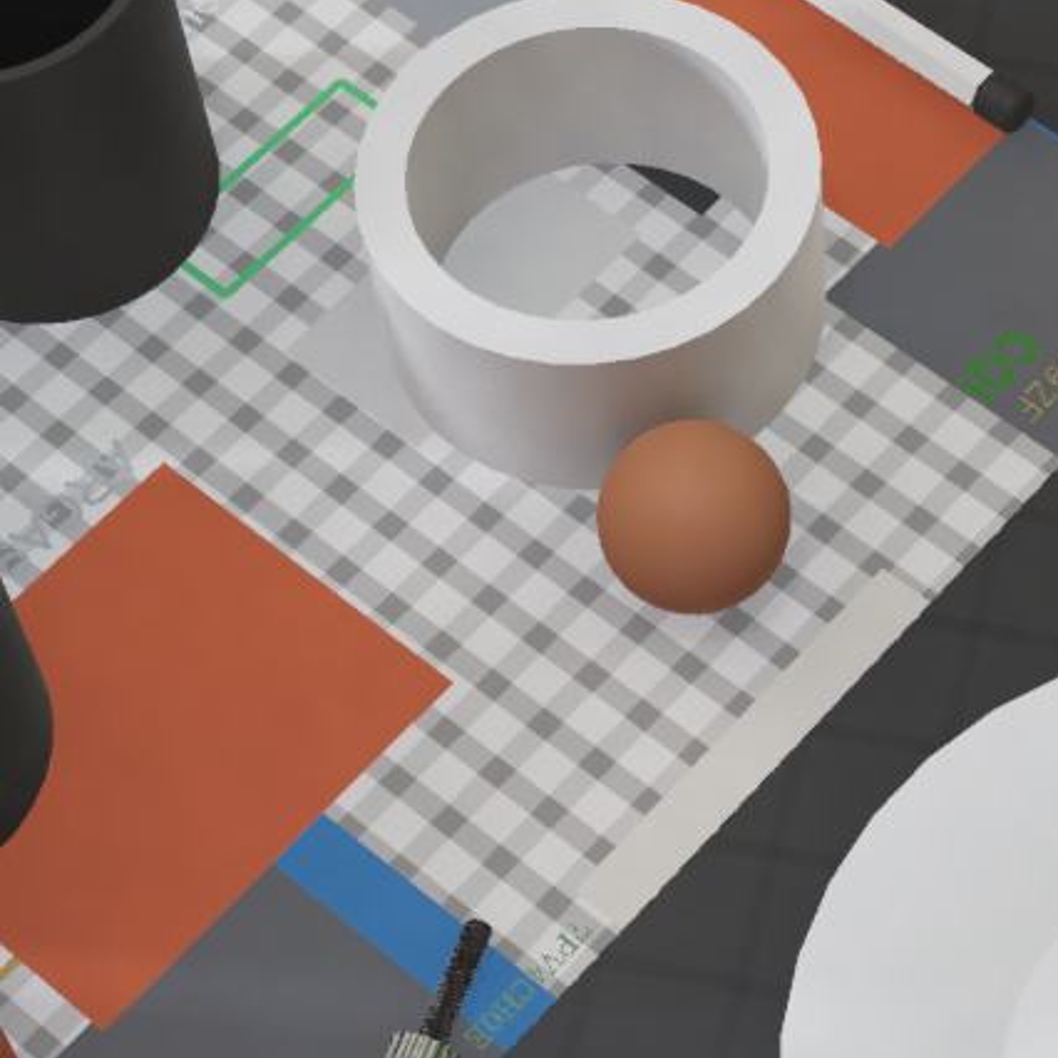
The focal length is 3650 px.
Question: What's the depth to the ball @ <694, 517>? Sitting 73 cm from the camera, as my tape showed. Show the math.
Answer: Distance = 73.0 cm, as given
No estimate is needed, so the answer is 73.0 cm.
